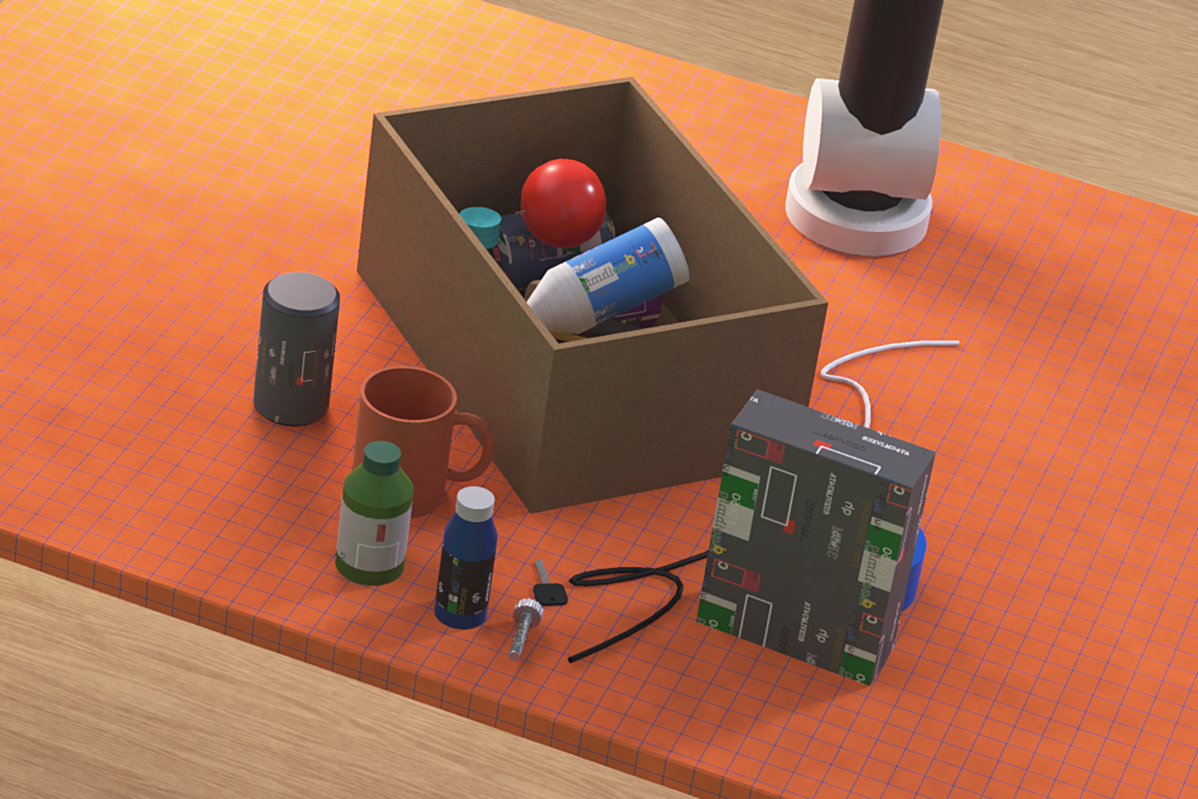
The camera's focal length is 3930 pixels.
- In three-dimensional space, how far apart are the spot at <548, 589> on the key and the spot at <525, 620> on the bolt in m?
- 0.07 meters.
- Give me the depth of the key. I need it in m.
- 3.25 meters.
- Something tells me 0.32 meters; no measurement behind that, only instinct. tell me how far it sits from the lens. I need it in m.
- 3.25 meters.
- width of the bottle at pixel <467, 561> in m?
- 0.04 meters.
